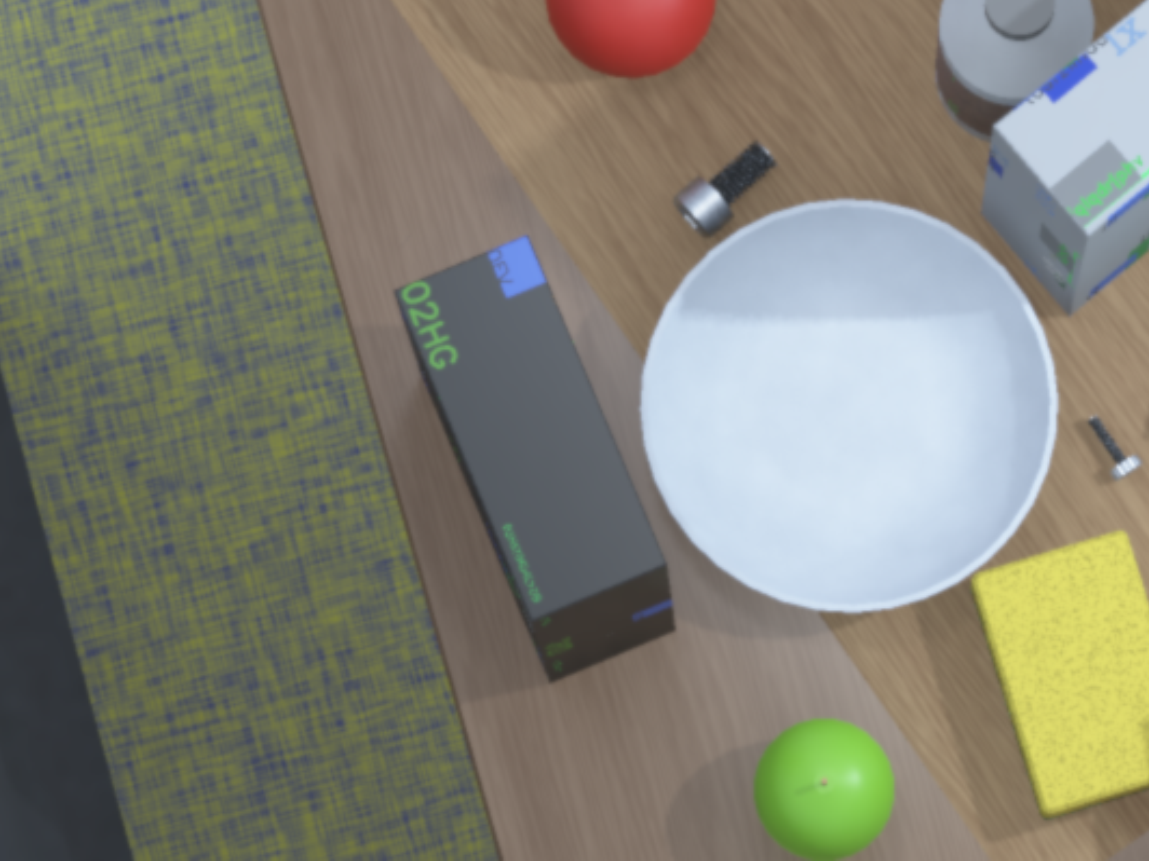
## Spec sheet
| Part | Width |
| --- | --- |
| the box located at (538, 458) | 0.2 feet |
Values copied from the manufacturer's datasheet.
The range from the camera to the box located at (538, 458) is 9.5 feet.
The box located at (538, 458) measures 0.2 feet across.
